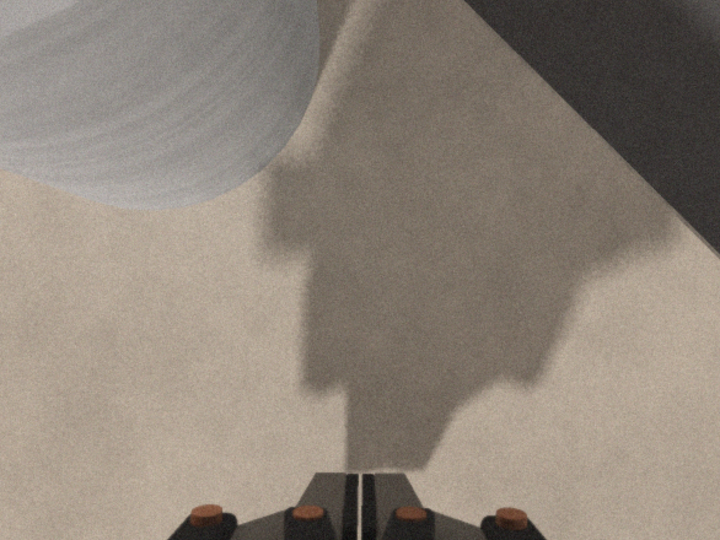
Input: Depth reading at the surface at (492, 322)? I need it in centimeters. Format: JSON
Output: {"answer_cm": 13.3}
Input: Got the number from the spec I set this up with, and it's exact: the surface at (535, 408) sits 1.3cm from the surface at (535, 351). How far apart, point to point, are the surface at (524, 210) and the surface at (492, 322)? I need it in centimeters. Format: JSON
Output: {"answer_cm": 2.7}
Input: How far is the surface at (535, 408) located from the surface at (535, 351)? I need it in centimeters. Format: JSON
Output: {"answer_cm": 1.3}
